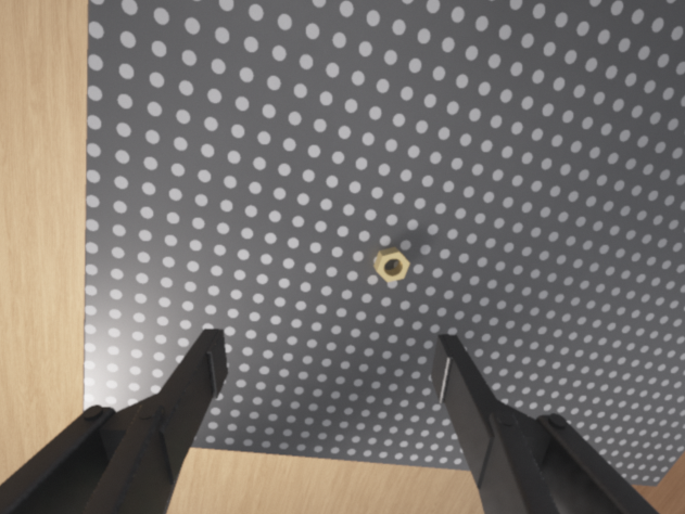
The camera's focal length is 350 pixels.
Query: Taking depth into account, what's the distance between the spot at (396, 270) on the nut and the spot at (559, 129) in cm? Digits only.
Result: 13.3
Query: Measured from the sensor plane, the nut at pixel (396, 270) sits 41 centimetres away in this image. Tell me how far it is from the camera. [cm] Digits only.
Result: 41
